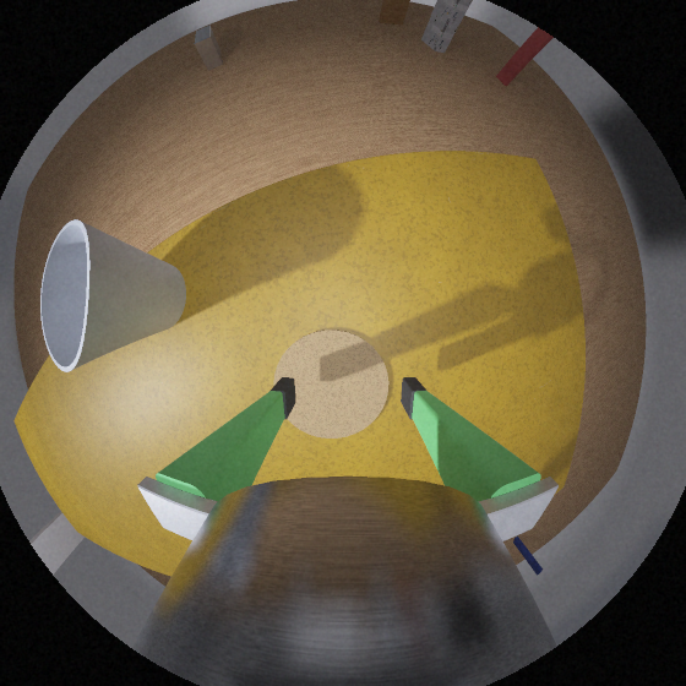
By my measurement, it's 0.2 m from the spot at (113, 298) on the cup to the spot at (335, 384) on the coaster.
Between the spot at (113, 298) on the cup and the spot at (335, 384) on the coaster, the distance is 0.2 m.
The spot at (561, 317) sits 0.23 m from the camera.
